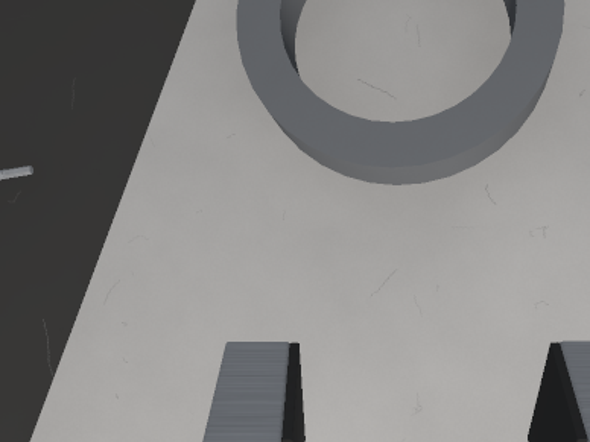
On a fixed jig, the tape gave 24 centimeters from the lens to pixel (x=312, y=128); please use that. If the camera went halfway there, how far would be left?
12 centimeters
